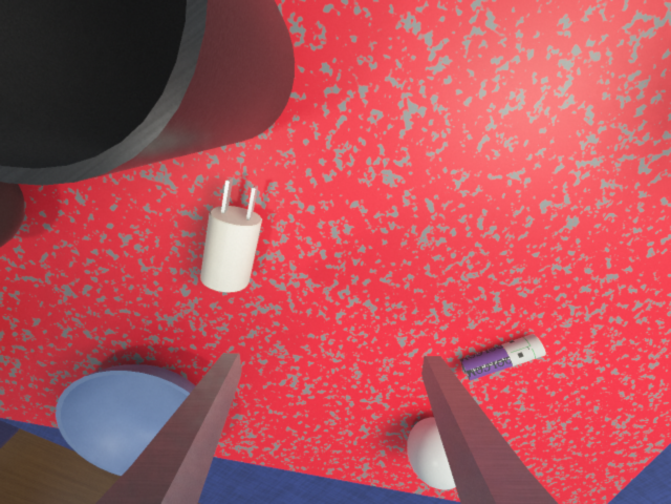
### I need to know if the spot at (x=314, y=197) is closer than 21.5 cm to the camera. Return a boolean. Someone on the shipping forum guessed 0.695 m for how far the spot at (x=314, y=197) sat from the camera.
true

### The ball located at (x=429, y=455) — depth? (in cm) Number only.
20.5

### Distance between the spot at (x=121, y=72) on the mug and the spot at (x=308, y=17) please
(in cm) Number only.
8.2

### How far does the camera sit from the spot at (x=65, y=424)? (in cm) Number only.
20.2

